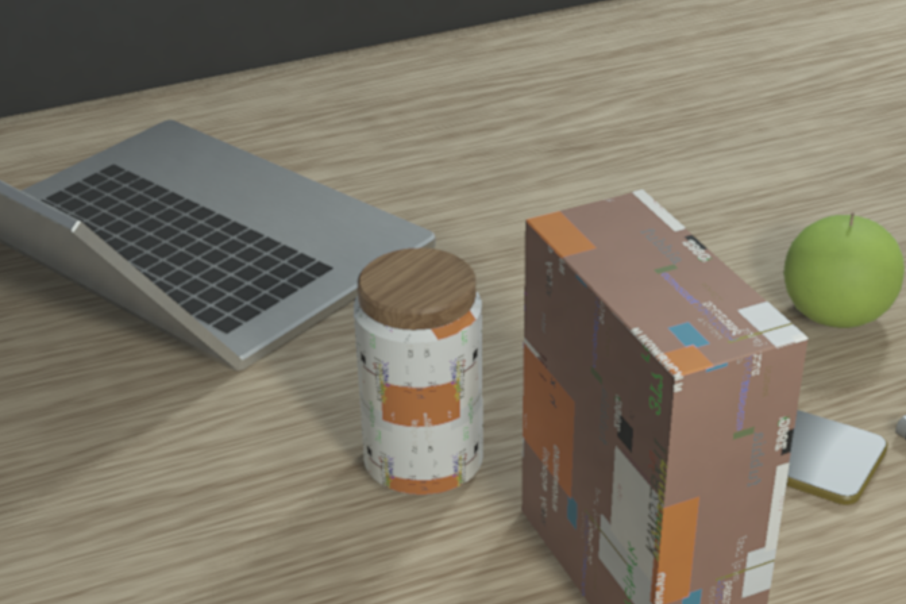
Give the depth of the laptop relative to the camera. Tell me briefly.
Maybe 121.7 centimeters.
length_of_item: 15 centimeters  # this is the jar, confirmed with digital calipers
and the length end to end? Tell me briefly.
15 centimeters, going by the figure you gave.
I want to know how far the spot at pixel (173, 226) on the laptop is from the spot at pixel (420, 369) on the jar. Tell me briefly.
38.2 centimeters
